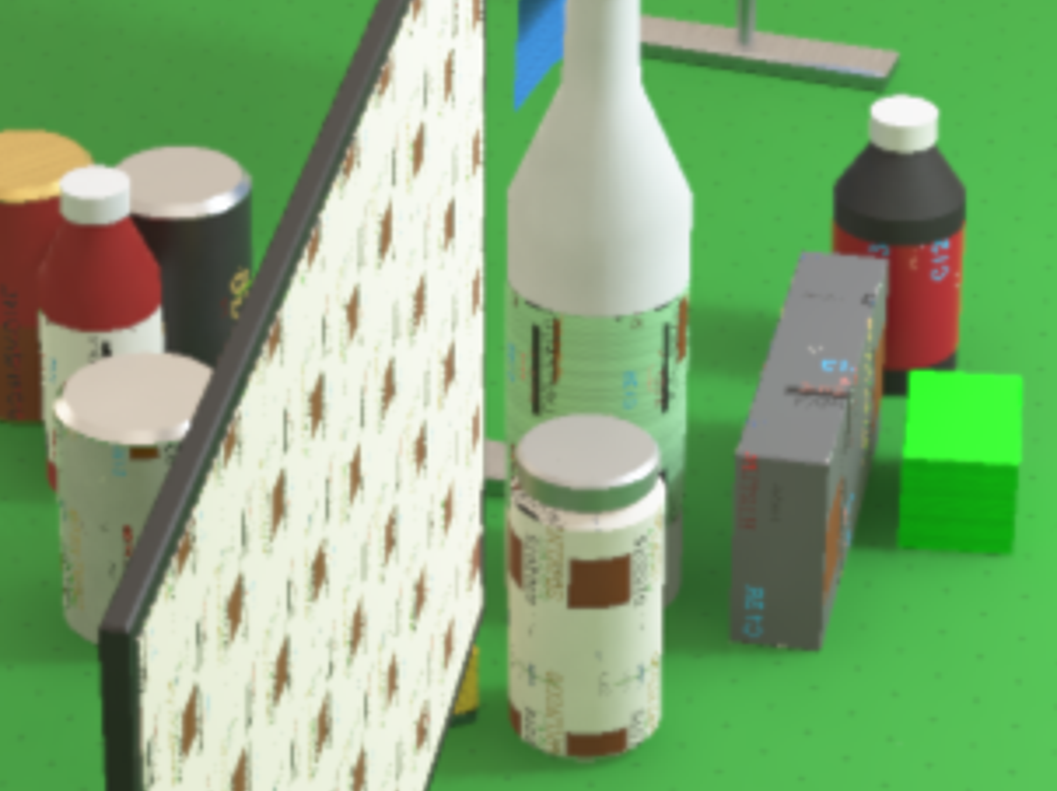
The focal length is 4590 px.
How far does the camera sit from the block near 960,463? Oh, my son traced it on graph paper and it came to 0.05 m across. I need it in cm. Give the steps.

Actual size = 5.0 cm, as given
Edge pixels: (906, 459), (1017, 466)
Apparent size = √((1017 - 906)² + (466 - 459)²) = 111 px
Distance = focal length × actual size / apparent size = 4590 × 5.0 / 111 = 206.8 cm
